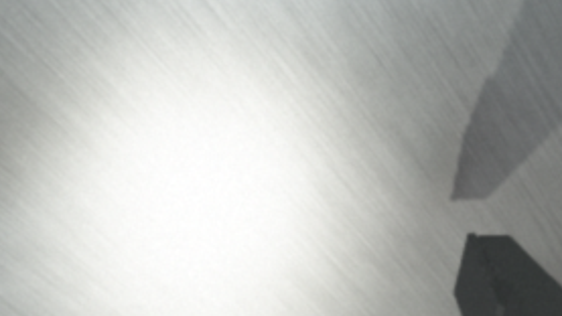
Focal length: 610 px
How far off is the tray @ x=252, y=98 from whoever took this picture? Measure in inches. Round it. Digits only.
5
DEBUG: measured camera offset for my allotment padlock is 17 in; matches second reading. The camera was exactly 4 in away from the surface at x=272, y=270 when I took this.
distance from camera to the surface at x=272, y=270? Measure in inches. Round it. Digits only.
4
